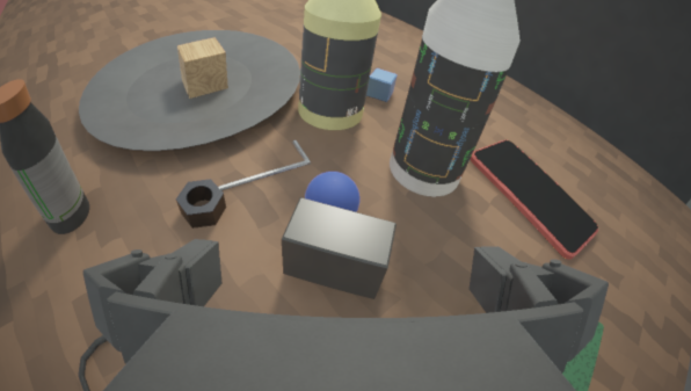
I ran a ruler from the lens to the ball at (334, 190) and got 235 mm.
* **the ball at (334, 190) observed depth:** 235 mm
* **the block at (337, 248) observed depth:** 198 mm
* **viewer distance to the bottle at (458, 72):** 210 mm
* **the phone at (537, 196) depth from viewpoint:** 299 mm
